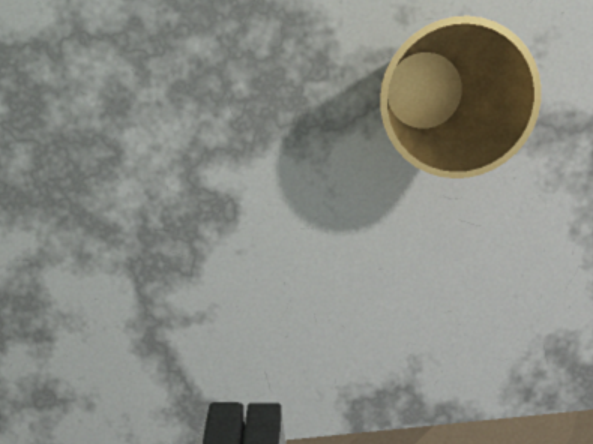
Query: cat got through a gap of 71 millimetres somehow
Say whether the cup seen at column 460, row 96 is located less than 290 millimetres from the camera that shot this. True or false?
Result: false
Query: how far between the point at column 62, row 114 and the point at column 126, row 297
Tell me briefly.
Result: Straight line: 118 millimetres.
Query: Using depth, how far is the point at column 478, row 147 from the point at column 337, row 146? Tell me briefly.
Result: Straight line: 93 millimetres.
